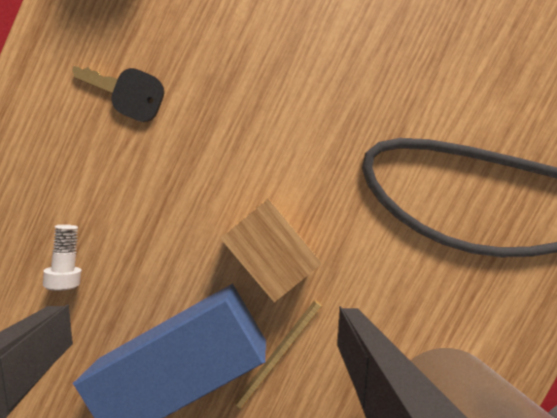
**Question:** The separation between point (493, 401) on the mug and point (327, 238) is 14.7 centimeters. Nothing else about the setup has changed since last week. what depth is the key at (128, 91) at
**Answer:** That's 24.2 centimeters.

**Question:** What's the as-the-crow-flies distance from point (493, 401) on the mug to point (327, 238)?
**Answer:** The stated value is 14.7 centimeters.

